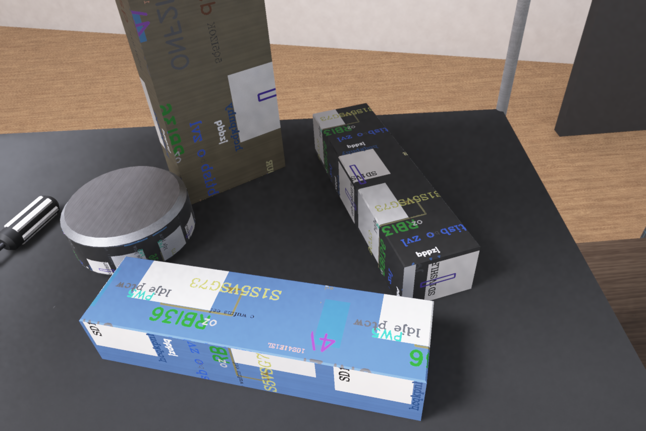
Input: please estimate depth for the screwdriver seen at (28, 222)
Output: The camera is 36.2 centimetres from the screwdriver seen at (28, 222).
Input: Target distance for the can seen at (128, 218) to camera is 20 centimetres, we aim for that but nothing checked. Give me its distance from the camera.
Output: Looks like 32.7 centimetres.
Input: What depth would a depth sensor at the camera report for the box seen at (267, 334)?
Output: I'd estimate 24.9 centimetres.
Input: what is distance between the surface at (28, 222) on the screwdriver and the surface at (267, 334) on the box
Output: roughly 22.4 centimetres
